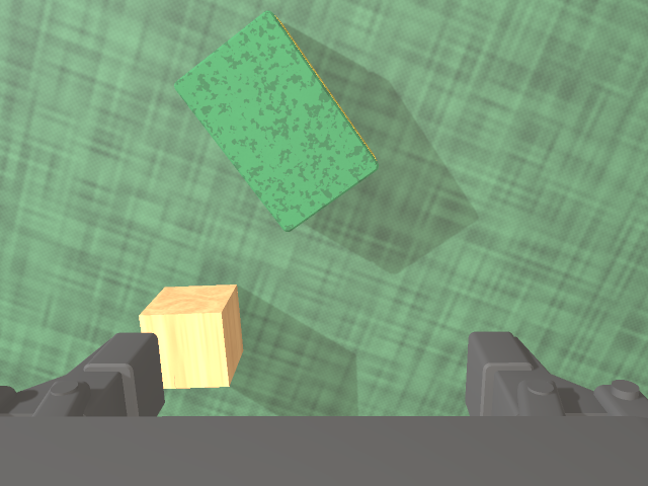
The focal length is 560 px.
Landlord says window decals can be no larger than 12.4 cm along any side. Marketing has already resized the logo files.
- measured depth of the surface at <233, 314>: 30.5 cm
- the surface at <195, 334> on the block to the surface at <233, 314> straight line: 2.9 cm
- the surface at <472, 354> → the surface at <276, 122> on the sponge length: 16.9 cm
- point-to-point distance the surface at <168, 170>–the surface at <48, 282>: 9.7 cm
